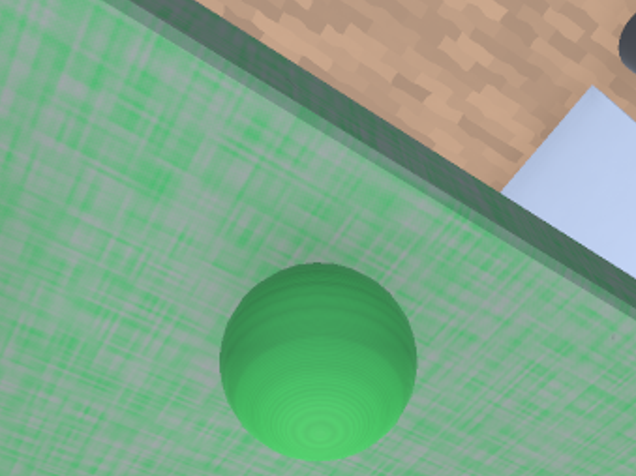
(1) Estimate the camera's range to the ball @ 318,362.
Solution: 11.8 cm
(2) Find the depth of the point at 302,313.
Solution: 12.3 cm
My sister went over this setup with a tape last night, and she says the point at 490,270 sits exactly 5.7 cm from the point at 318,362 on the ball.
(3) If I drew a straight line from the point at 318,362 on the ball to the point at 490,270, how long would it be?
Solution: 5.7 cm
